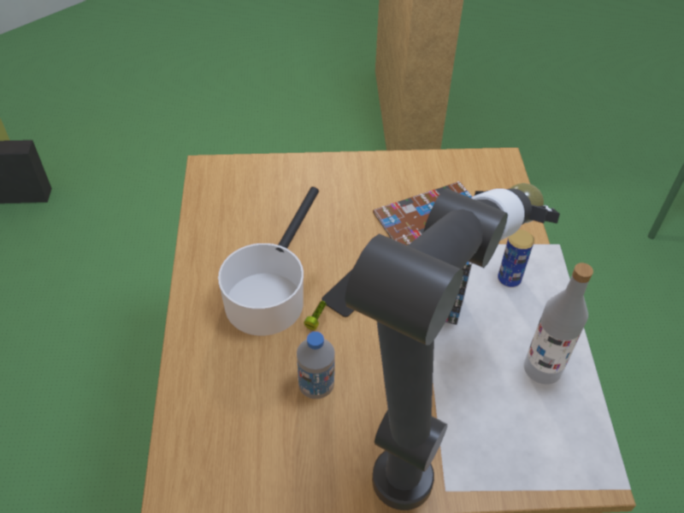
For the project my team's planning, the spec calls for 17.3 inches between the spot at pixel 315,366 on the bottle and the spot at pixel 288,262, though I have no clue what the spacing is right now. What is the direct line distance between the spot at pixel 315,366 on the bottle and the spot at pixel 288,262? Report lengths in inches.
11.7 inches
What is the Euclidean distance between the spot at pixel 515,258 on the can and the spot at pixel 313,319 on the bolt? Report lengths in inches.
17.1 inches
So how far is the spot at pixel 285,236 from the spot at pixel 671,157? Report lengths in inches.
89.7 inches
